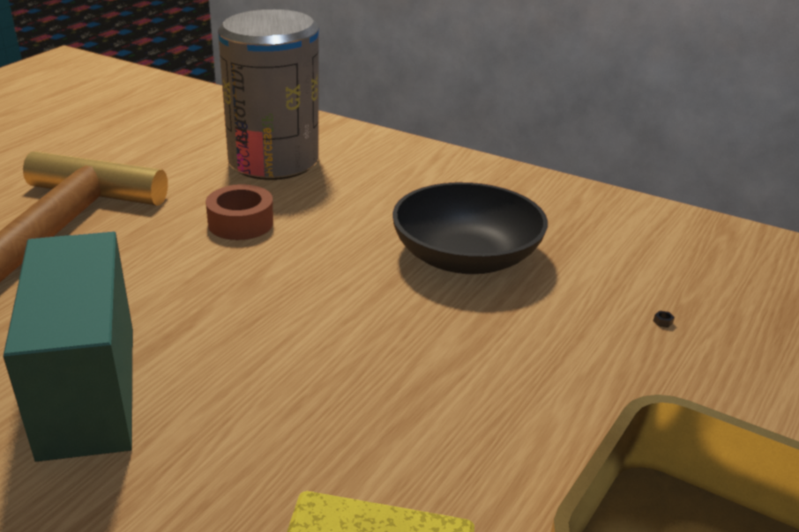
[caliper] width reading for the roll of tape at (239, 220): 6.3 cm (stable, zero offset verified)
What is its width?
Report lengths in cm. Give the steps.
Real size = 6.3 cm (given)
Answer: 6.3 cm
